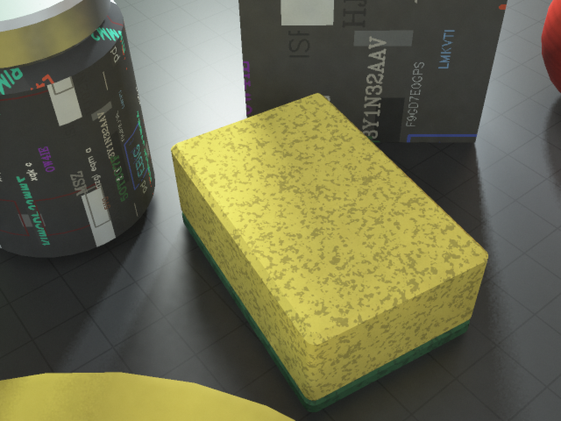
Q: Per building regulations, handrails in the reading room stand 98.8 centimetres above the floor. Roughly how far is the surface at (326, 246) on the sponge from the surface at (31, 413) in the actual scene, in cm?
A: 9.5 centimetres
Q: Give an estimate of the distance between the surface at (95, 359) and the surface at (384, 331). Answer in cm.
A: 9.4 centimetres
